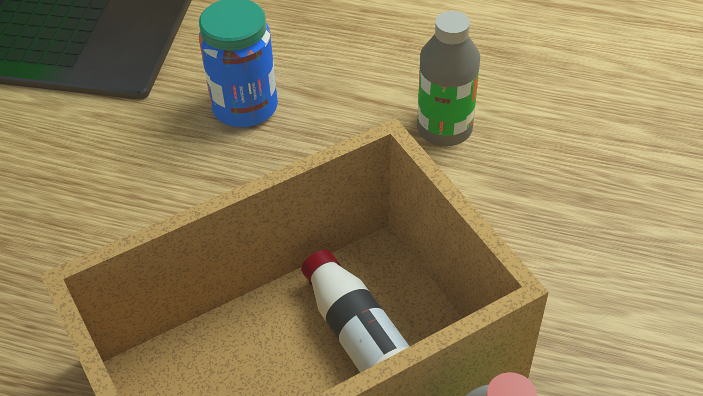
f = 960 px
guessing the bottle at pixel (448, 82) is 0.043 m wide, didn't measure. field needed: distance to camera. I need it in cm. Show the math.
Actual size ≈ 5.3 cm
Edge pixels: (419, 77), (477, 80)
Apparent size = √((477 − 419)² + (80 − 77)²) = 58 px
Depth = focal length × actual size ÷ apparent size = 960 × 5.3 ÷ 58 = 87.7 cm
